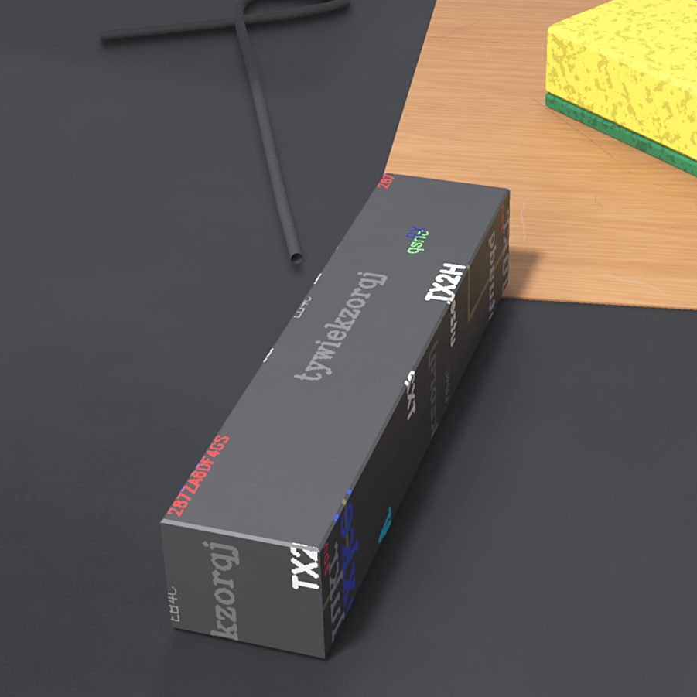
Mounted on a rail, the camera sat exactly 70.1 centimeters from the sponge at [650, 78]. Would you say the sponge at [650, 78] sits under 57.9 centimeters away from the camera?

no

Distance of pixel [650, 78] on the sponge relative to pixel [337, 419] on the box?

It comes to 24.6 centimeters.

